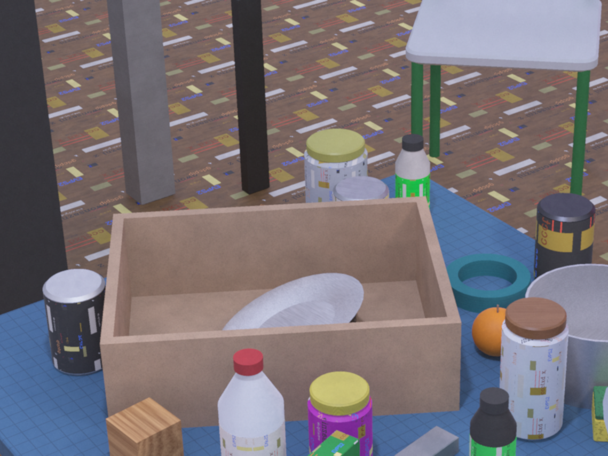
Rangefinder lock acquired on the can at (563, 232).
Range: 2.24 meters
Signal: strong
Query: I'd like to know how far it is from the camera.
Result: It's 2.24 meters, as stated.
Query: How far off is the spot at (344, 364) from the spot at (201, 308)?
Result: Straight line: 0.36 meters.
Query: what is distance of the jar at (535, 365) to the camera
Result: The camera is 1.91 meters from the jar at (535, 365).
